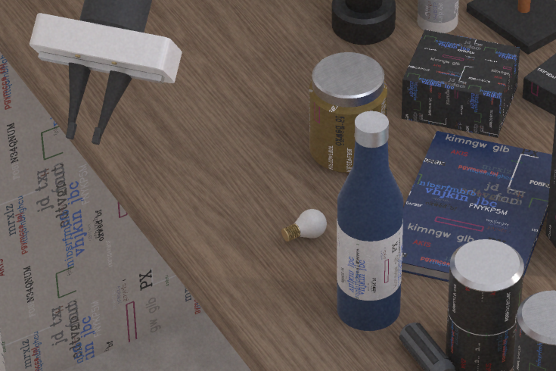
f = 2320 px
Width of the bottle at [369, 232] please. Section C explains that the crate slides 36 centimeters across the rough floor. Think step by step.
Distance ≈ 209.5 cm
Opposite edges: (337, 220), (402, 221)
Size in the image = sqrt((402 - 337)^2 + (221 - 220)^2) = 65 px
Actual size = distance * size in the image / focal length = 209.5 * 65 / 2320 = 5.9 cm
